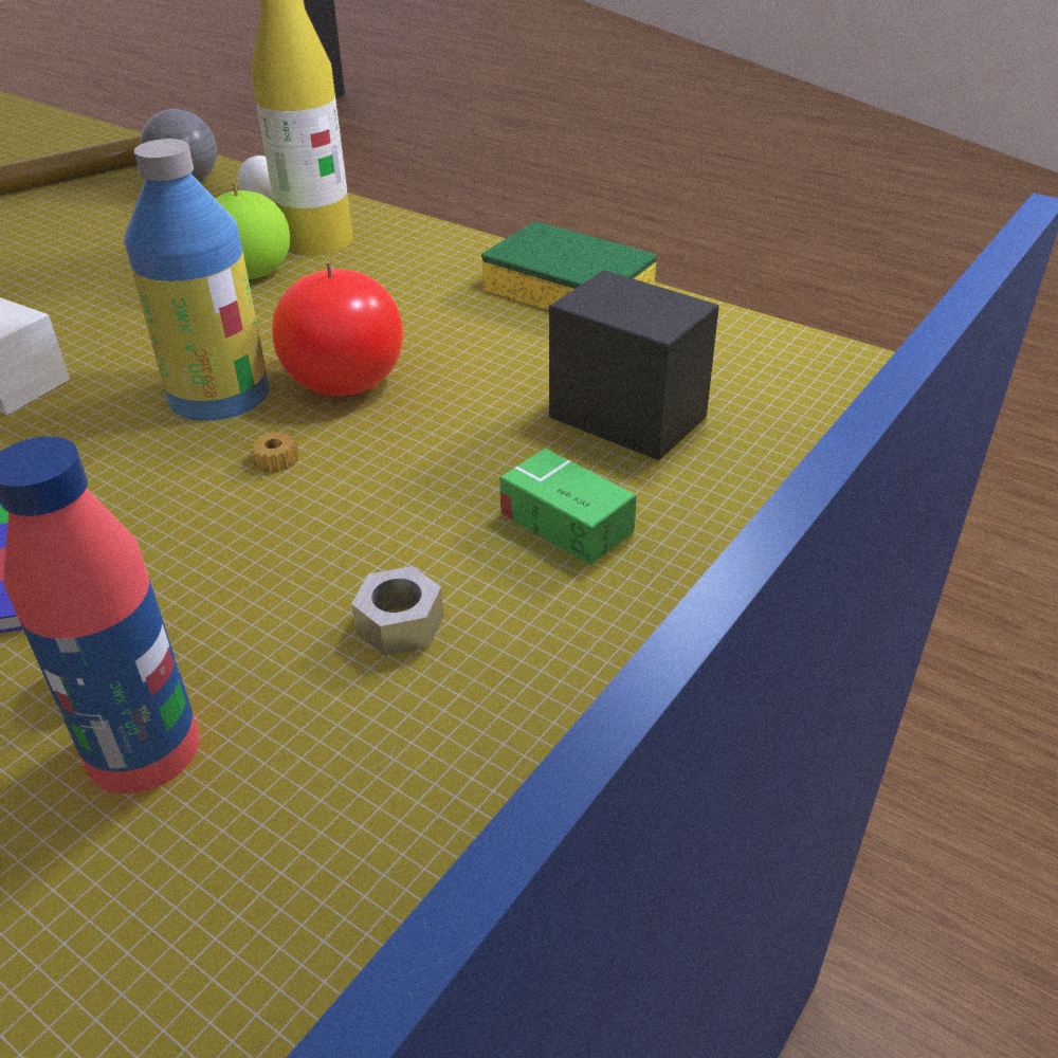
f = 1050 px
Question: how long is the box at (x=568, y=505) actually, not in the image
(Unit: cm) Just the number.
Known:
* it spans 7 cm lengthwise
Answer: 7

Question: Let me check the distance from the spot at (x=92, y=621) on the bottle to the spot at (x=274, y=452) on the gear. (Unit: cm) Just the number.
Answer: 24

